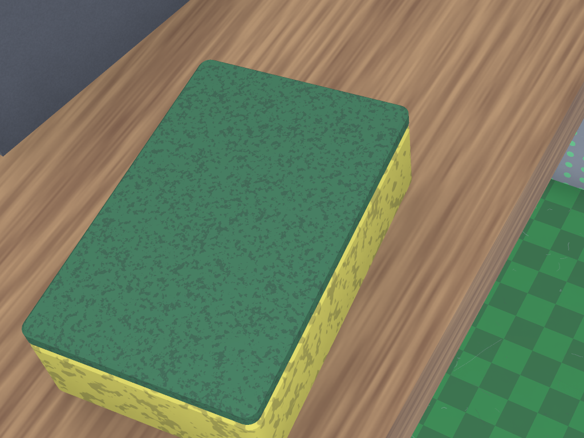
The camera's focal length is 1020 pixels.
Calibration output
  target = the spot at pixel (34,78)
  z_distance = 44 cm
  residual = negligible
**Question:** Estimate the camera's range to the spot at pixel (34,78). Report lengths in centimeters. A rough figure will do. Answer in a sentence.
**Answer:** It's 44 cm.

